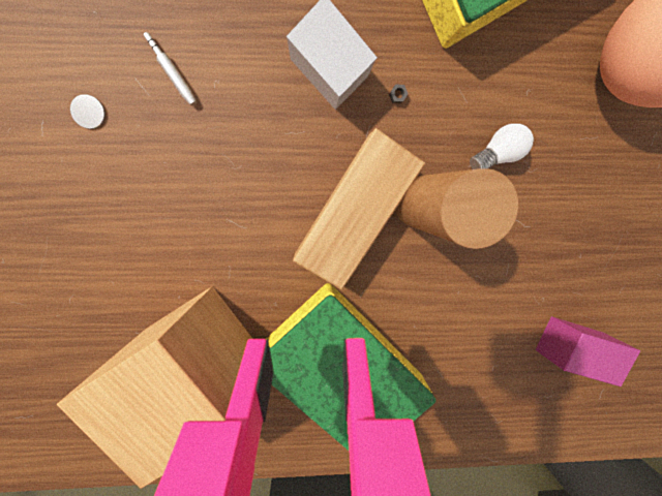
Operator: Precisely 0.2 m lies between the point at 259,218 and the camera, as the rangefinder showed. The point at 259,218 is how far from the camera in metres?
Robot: 0.2 m.
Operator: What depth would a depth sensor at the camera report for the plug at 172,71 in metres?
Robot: Depth: 0.174 m.
